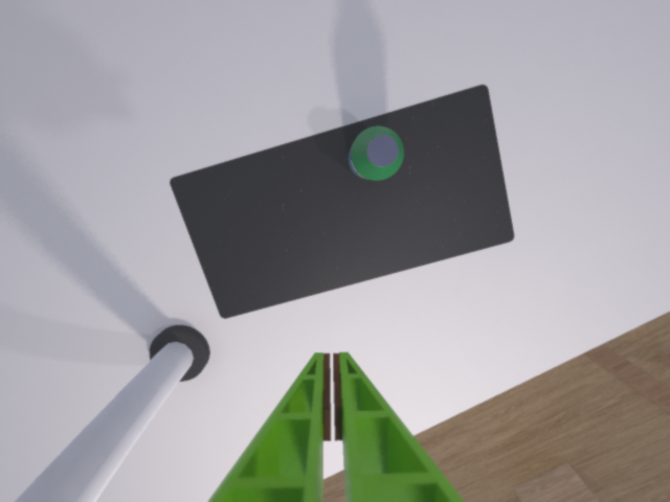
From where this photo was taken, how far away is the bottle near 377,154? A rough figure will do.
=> Around 34 centimeters.
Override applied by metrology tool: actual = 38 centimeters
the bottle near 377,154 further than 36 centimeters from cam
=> yep
